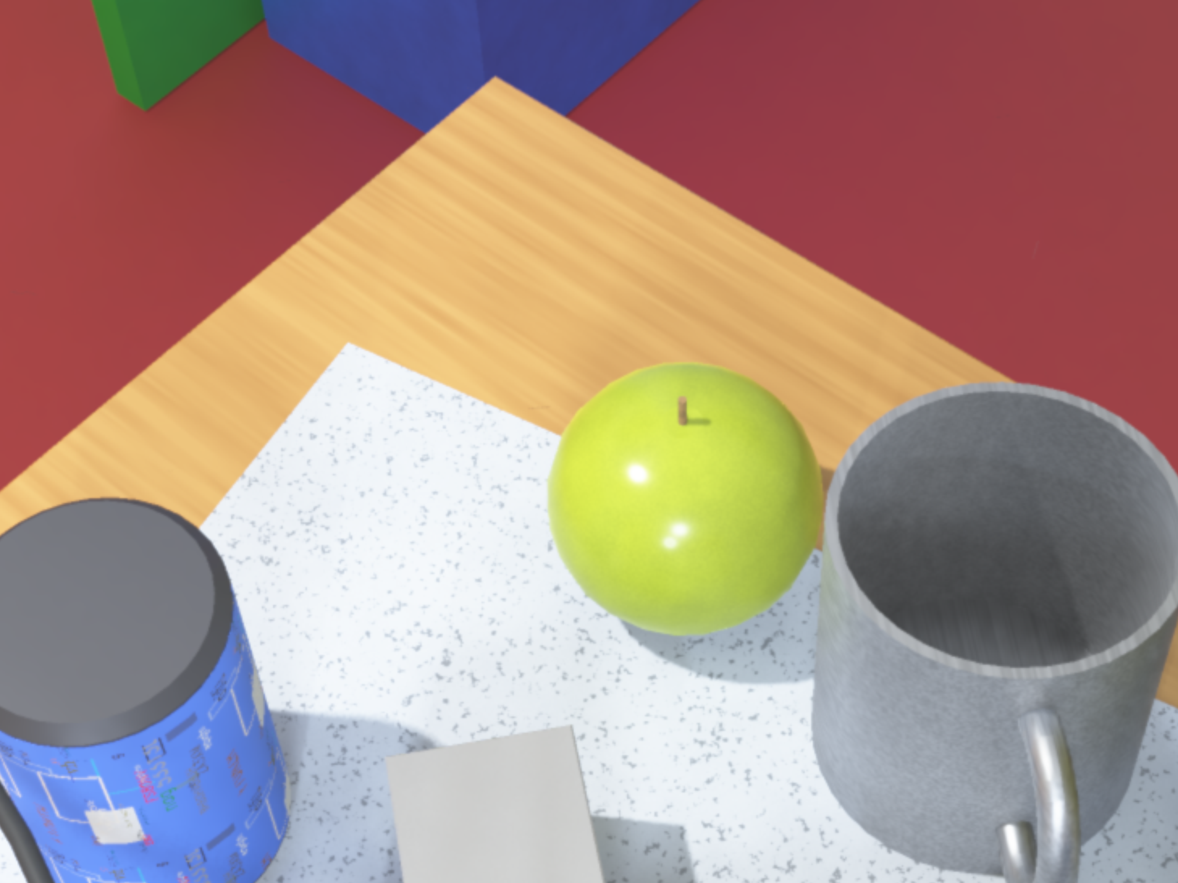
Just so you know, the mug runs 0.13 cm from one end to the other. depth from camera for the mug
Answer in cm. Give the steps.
0.13 cm can't be right, so I'll go by the picture.
Actual span ≈ 13.3 cm
Edges: (913, 860), (1052, 390)
Span in the image = √((1052 − 913)² + (860 − 390)²) = 490 px
Focal length ≈ 2350 px
Depth = focal length × actual span ÷ span in the image = 2350 × 13.3 ÷ 490 = 63.8 cm
